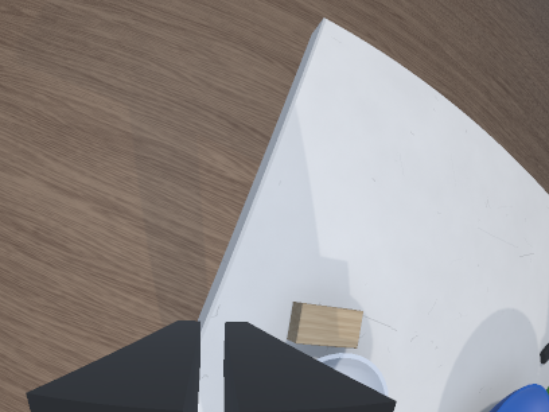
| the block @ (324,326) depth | 20.9cm. |
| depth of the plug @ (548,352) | 30.4cm. |
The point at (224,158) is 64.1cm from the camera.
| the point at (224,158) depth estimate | 64.1cm. |
